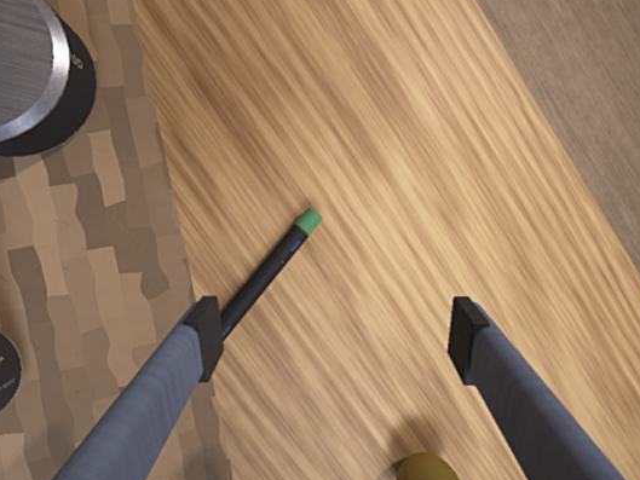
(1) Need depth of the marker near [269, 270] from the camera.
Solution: 19.1 cm
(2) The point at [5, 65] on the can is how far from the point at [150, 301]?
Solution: 13.3 cm
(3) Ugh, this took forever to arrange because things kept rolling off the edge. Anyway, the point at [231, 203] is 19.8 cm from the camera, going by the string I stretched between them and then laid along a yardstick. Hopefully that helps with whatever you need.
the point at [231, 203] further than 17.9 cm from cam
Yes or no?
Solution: yes
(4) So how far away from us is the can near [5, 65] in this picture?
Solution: 14.5 cm
